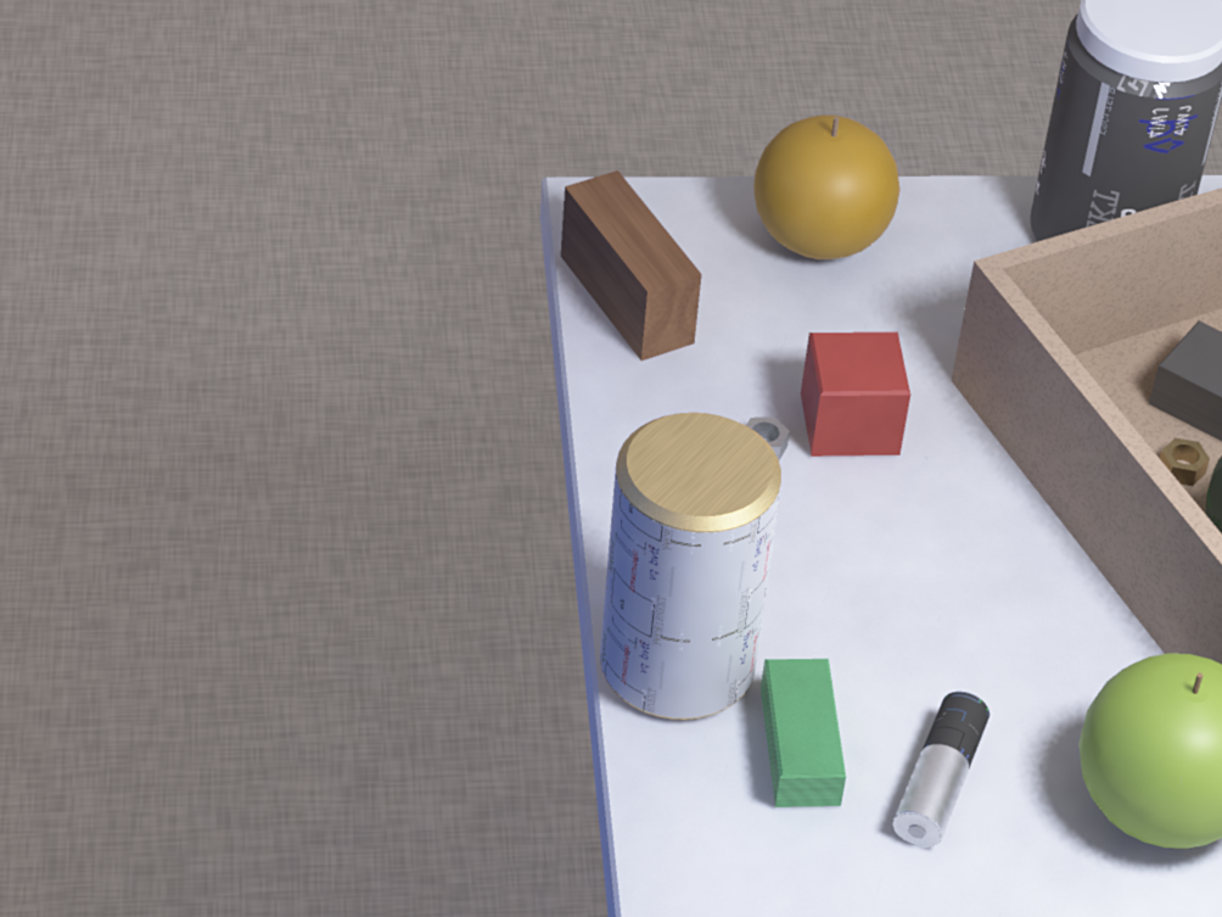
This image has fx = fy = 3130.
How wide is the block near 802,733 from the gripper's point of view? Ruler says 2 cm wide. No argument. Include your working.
Actual size ≈ 2.0 cm (given)
Answer: 2.0 cm
